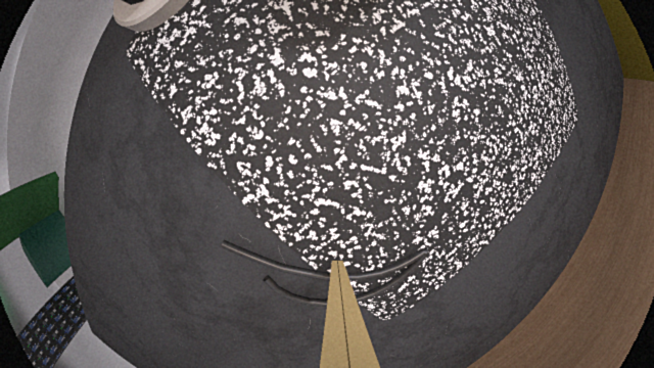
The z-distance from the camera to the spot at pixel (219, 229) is 14.8 cm.
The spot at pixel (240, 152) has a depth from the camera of 13.1 cm.
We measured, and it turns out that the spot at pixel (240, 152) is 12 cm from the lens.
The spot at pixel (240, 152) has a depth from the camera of 12 cm.
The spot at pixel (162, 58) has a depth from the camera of 9.6 cm.
